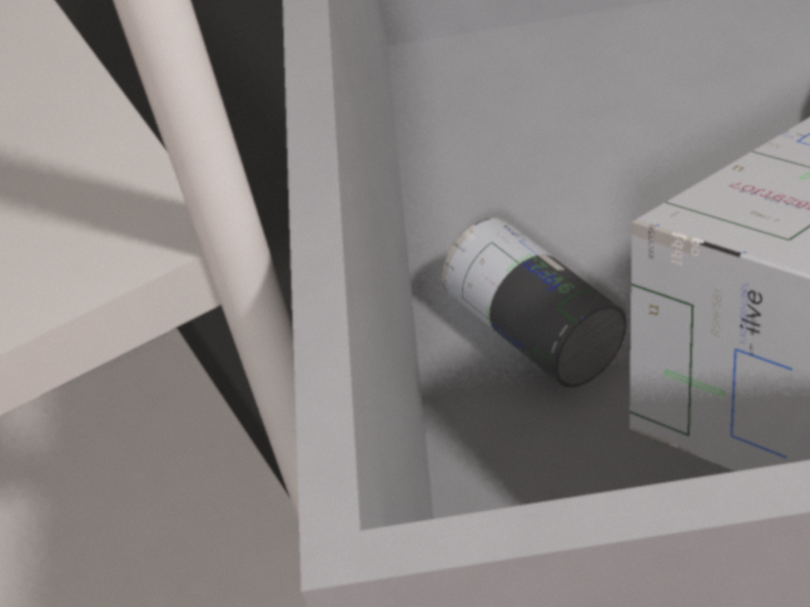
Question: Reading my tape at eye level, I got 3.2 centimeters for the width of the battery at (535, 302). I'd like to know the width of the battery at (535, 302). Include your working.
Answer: Actual size = 3.2 cm, as given
No estimate is needed, so the answer is 3.2 cm.
